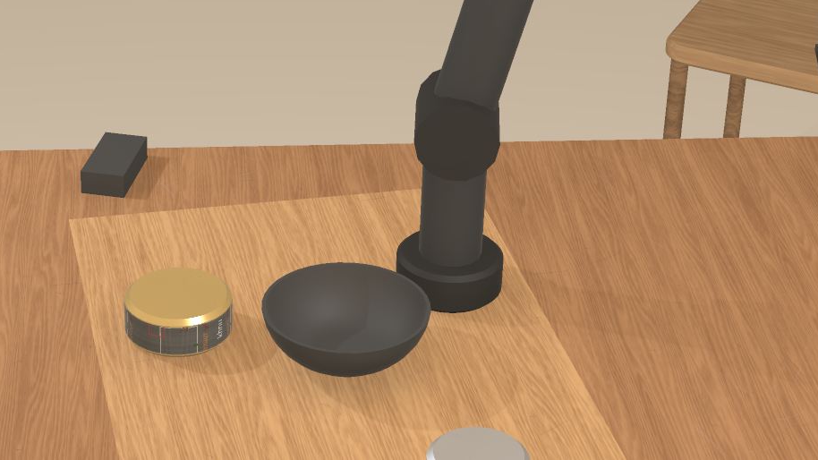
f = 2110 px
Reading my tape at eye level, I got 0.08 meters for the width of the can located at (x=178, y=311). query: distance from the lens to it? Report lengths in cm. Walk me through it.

Actual size = 8.0 cm (given)
Edges: (124, 312), (232, 312)
Apparent size = 232 − 124 = 108 px
Depth = focal length × actual size / apparent size = 2110 × 8.0 / 108 = 156.3 cm
